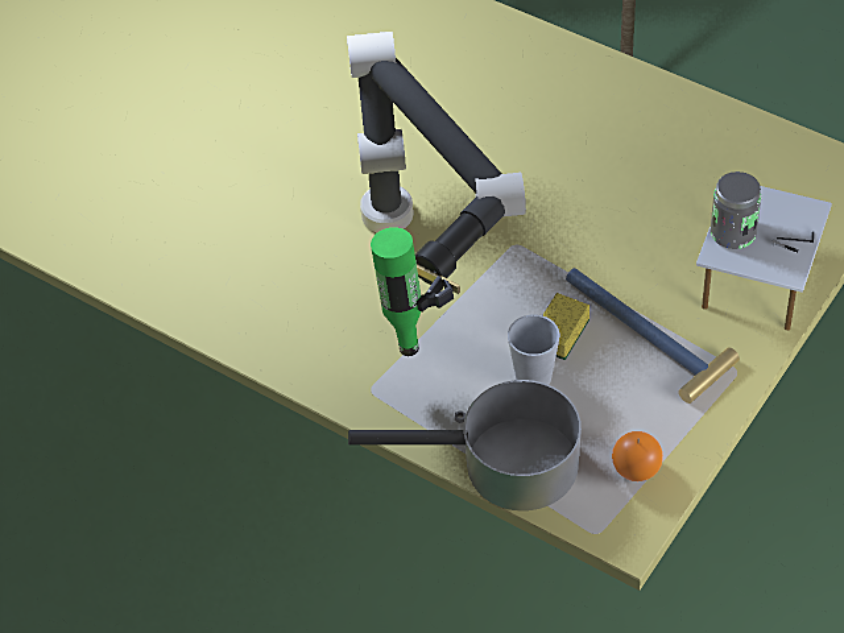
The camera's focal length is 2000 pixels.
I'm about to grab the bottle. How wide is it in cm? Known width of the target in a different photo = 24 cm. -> Around 6 cm.
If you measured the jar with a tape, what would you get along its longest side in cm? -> Around 12 cm.
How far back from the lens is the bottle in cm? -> Around 285 cm.
